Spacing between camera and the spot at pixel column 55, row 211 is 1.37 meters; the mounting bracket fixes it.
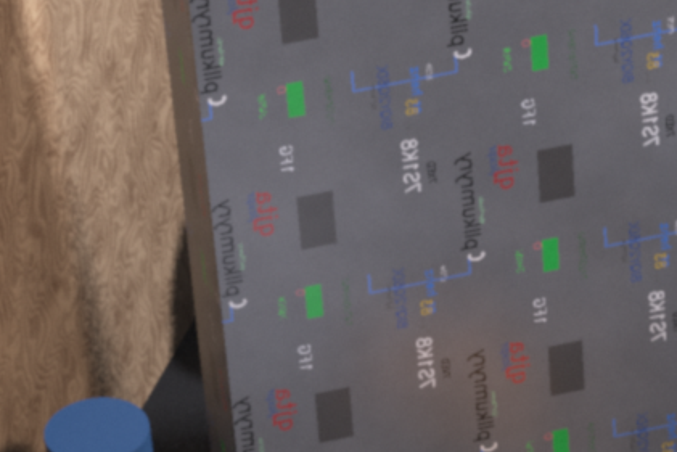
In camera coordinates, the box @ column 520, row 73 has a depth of 1.29 meters.
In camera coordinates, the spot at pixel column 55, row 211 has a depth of 1.37 meters.
